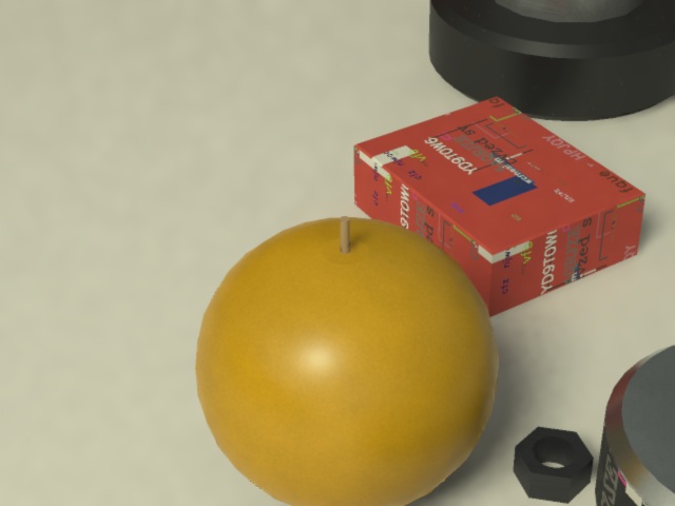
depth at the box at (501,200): 0.448 m
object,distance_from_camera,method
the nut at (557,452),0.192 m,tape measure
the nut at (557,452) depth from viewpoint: 0.192 m
